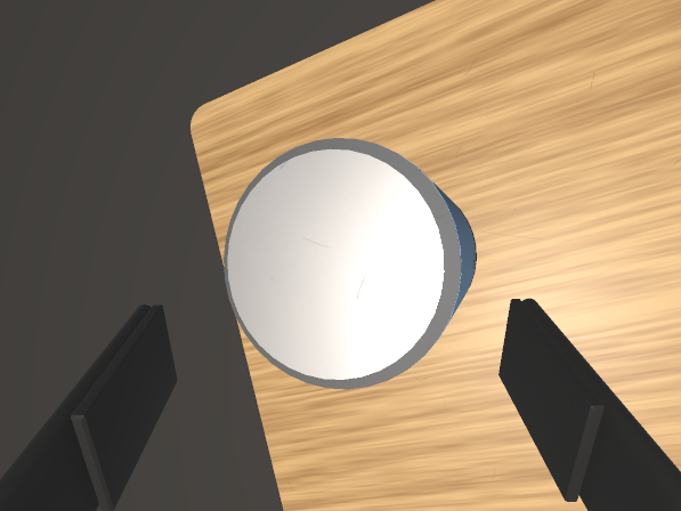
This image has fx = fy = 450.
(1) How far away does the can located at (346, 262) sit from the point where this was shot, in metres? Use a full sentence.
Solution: Along the camera's viewing axis, the can located at (346, 262) is 0.127 m out.
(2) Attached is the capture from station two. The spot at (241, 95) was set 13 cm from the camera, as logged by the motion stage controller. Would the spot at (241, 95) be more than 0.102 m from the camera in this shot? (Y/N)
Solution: Y
